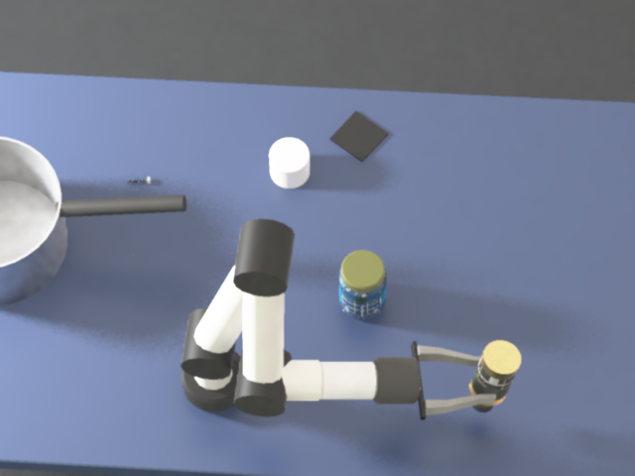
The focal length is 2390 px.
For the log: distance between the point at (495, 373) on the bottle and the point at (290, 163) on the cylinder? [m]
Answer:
about 0.46 m
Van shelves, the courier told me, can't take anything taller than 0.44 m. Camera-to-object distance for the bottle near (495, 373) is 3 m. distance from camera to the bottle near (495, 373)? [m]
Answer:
3 m
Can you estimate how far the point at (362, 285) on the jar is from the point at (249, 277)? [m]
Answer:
about 0.36 m
